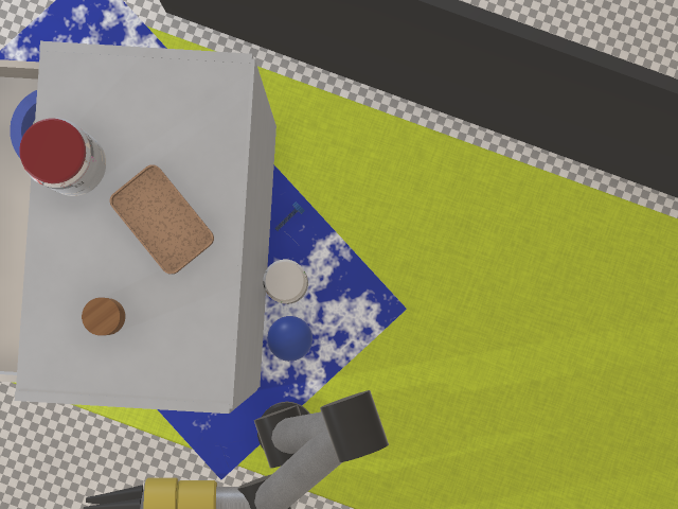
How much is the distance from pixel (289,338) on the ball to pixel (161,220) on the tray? 0.5 meters or so.
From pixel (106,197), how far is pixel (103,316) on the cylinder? Roughly 0.14 meters in a straight line.
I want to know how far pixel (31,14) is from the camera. 2.82 meters or so.
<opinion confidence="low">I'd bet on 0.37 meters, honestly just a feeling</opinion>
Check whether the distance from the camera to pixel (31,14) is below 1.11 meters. No
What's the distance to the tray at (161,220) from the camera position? It's about 1.54 meters away.
